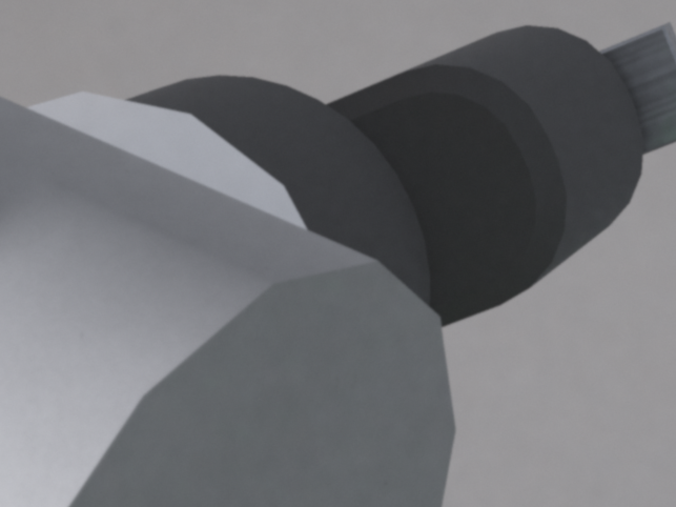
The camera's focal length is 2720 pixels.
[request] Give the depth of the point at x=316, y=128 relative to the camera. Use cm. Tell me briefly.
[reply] 41.5 cm, roughly.
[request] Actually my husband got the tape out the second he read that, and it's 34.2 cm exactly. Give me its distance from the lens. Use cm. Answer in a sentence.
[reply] You said it's 34.2 cm.
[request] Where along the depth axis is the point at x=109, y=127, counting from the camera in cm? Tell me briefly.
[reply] Depth: 29.9 cm.
